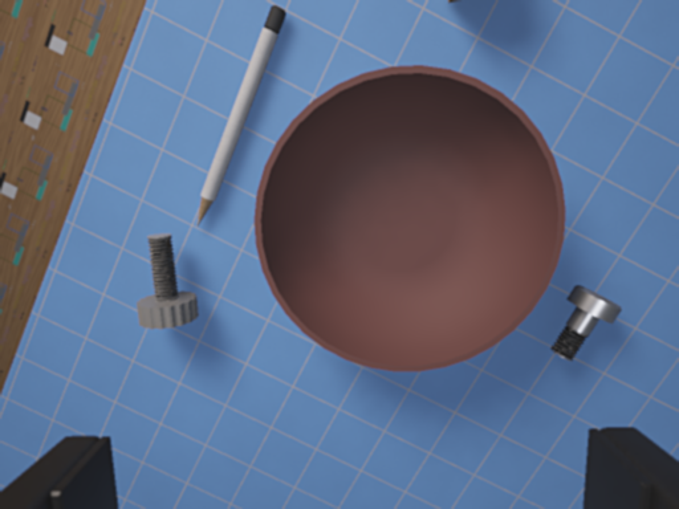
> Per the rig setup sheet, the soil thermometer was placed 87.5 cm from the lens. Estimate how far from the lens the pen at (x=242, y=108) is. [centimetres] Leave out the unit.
22.1
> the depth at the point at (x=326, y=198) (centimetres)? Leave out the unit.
22.9
